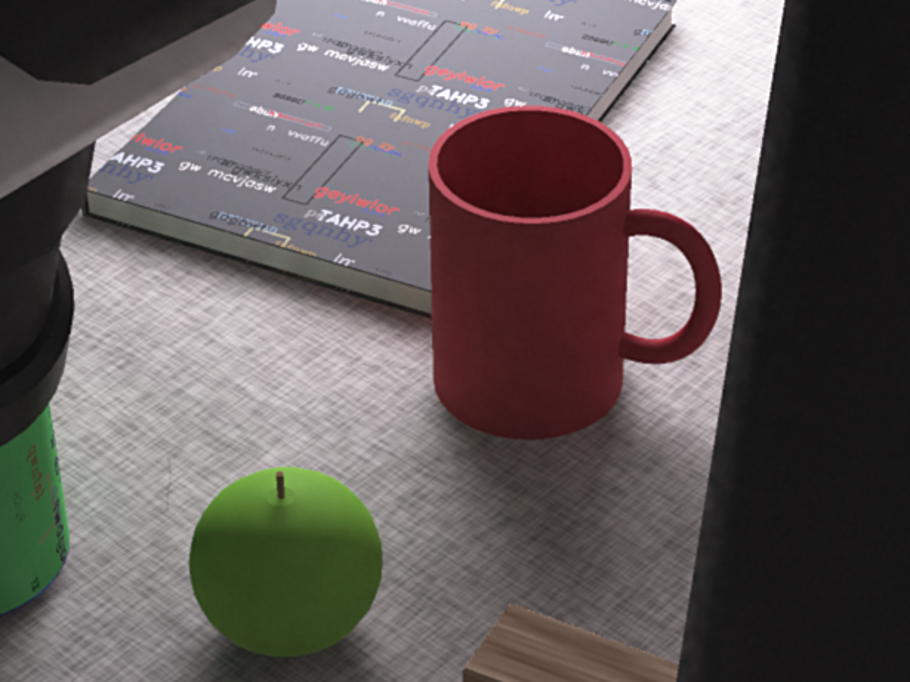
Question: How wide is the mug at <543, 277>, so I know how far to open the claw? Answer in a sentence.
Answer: My estimate is 4.1 inches.

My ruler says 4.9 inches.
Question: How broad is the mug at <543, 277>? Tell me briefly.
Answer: 4.9 inches

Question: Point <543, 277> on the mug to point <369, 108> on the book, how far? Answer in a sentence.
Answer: I get 10.4 inches.

